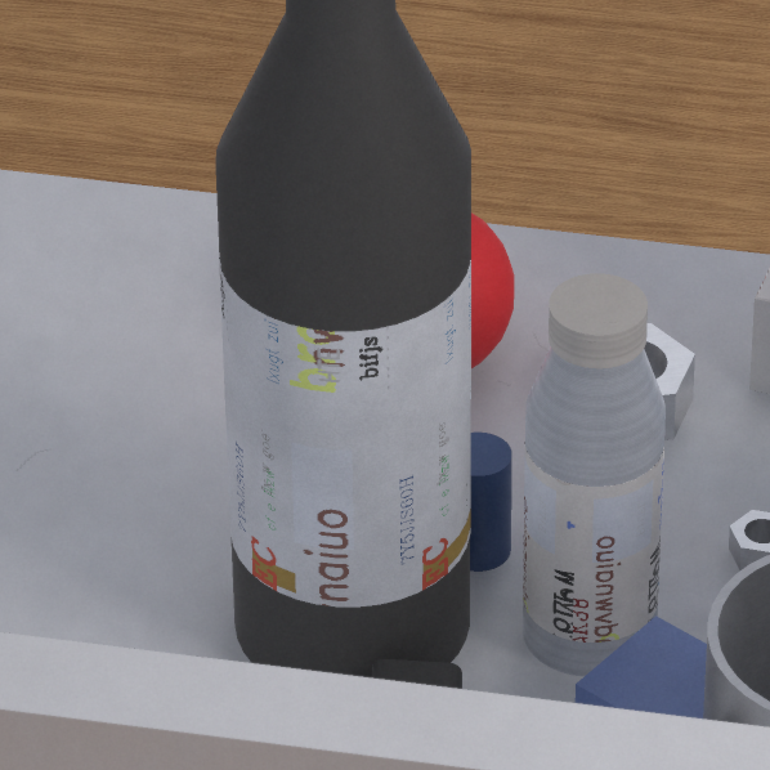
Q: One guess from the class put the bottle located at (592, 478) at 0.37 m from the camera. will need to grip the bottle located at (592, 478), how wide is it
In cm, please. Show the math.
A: Depth ~ 138.7 cm
Opposite edges: (524, 473), (662, 476)
Size in the image = sqrt((662 - 524)**2 + (476 - 473)**2) = 138 px
Focal length ~ 4490 px
True size = depth * size in the image / focal length = 138.7 * 138 / 4490 = 4.3 cm
